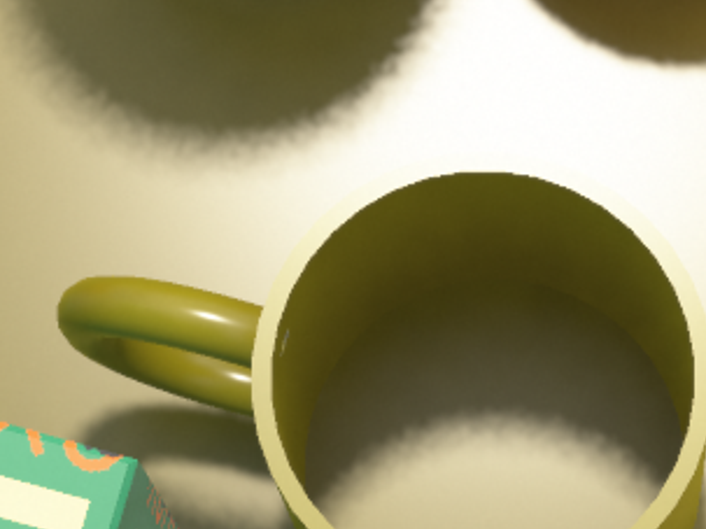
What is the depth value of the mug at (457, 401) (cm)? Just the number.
79.3

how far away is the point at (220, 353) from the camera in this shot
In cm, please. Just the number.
72.5

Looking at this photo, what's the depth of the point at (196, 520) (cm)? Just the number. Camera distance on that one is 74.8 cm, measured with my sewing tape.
74.8

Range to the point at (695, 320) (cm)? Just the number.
66.7

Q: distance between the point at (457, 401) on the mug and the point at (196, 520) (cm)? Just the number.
4.6

